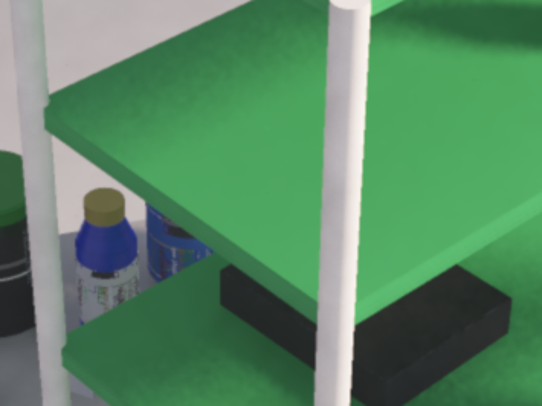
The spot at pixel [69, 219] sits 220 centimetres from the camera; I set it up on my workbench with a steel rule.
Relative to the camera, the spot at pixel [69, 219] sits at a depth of 220 centimetres.
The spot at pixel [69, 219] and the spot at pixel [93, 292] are 109.4 centimetres apart.
